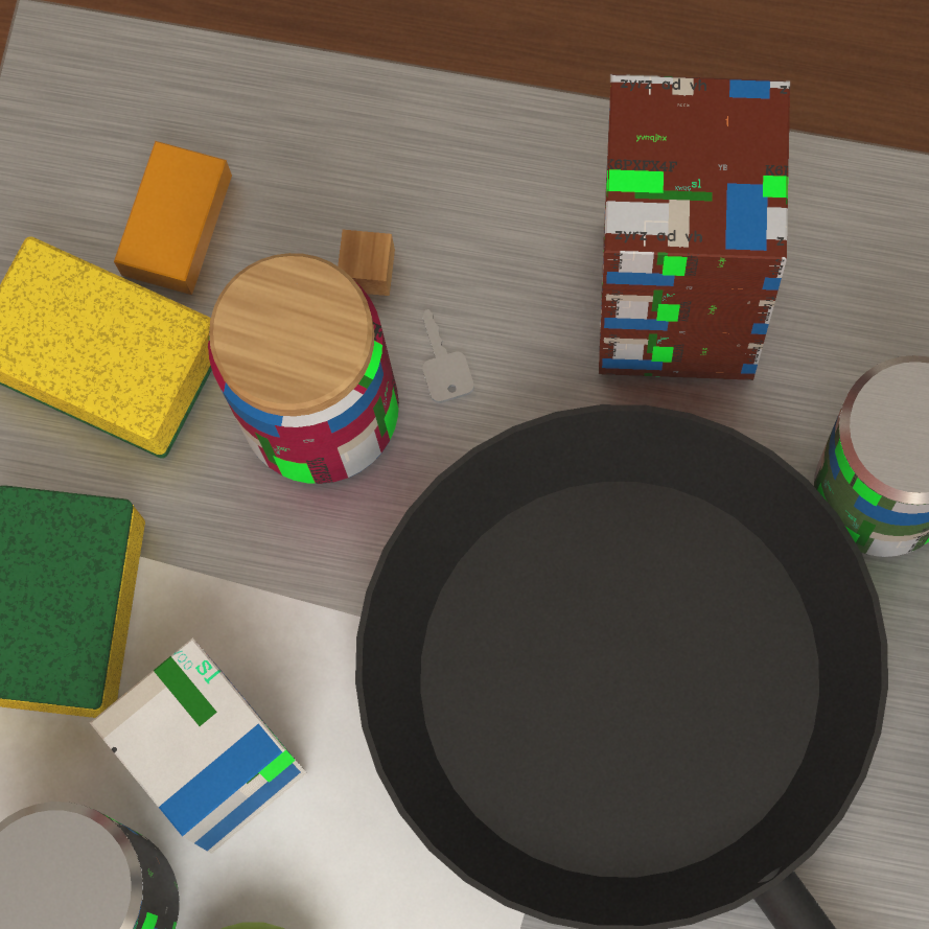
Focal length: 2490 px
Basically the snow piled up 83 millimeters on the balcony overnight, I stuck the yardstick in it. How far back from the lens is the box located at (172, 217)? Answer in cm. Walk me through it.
Physical size ~ 6.7 cm
Opposite edges: (151, 284), (195, 152)
Size in pixels = sqrt((195 - 151)**2 + (284 - 152)**2) = 139 px
Distance from the camera = focal length * physical size / size in pixels = 2490 * 6.7 / 139 = 120.0 cm
